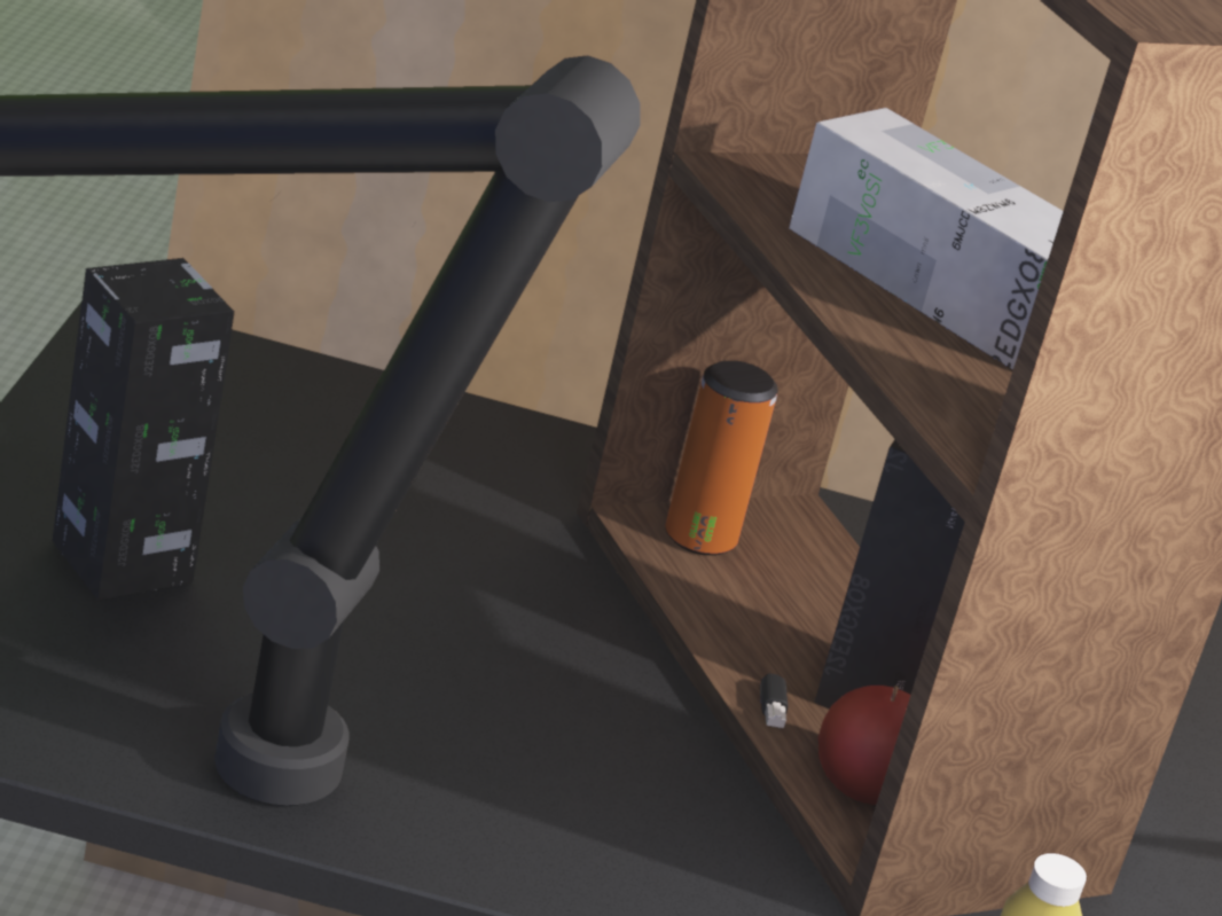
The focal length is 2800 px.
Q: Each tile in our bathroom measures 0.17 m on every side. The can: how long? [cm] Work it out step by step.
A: Distance: about 195.3 cm
Edge pixels: (697, 552), (745, 362)
Size in the image = sqrt((745 - 697)^2 + (552 - 362)^2) = 196 px
Actual size = distance * size in the image / focal length = 195.3 * 196 / 2800 = 13.7 cm
